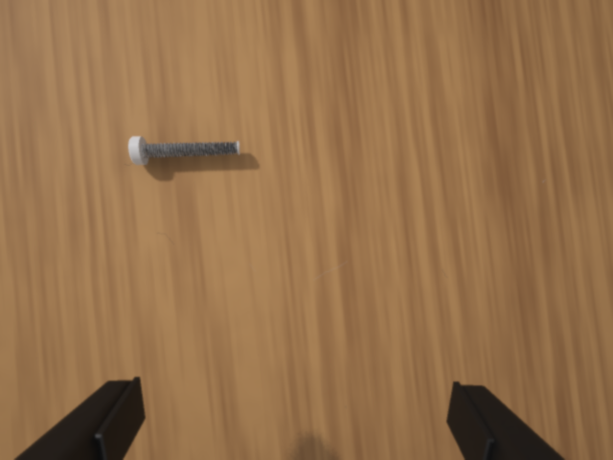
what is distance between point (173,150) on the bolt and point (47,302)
6.7 cm

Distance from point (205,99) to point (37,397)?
11.7 cm

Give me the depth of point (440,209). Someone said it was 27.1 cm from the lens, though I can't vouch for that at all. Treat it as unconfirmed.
13.3 cm

